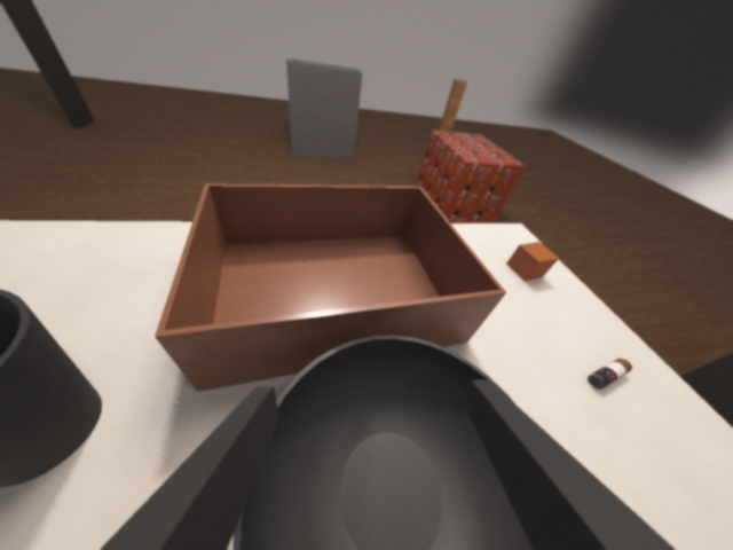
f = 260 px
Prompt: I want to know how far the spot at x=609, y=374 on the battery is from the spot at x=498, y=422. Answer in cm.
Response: Roughly 25 centimeters.

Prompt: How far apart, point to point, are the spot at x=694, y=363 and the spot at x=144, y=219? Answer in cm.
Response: My estimate is 301 centimeters.

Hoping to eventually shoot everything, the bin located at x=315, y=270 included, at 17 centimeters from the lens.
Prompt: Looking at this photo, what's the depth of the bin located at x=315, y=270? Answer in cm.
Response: Roughly 31 centimeters.

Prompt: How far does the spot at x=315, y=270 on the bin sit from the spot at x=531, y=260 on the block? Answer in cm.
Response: Roughly 28 centimeters in a straight line.

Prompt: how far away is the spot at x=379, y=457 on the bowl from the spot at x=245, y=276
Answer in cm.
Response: Around 22 centimeters.

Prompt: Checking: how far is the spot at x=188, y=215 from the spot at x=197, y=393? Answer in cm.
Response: That's roughly 172 centimeters.

